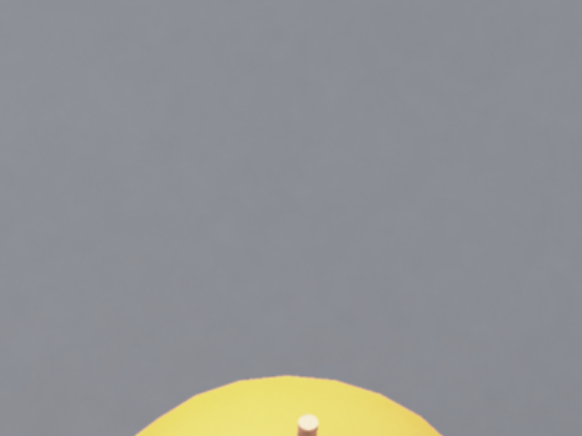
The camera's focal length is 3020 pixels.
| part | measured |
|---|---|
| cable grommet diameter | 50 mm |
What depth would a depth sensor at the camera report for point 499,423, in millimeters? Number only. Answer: 462
